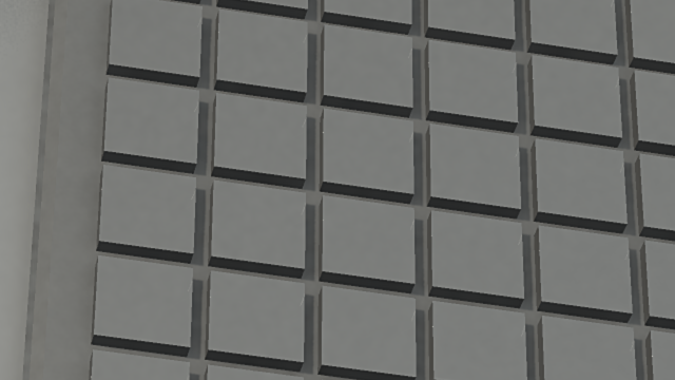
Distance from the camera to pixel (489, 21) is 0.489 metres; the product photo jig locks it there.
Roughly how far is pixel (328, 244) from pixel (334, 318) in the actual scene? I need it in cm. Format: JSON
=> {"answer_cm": 1.2}
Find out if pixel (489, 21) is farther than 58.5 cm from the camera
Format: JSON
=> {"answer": false}
